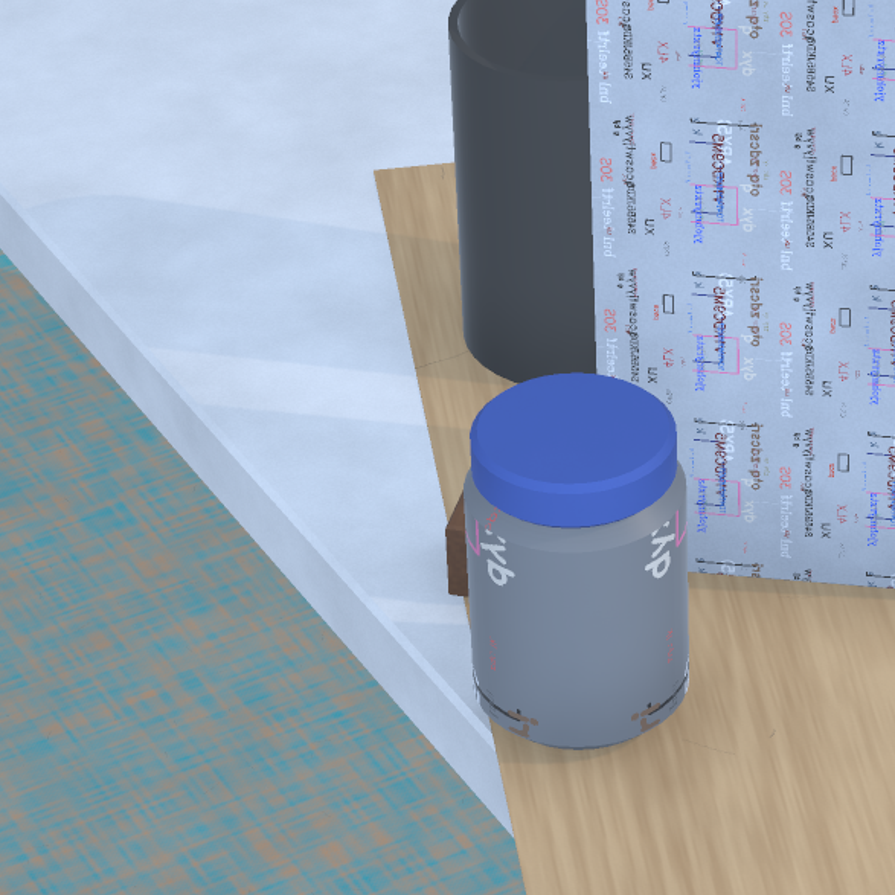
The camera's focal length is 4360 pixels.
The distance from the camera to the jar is 47 inches.
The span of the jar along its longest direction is 4.2 inches.
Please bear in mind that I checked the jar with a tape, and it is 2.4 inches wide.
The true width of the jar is 2.4 inches.
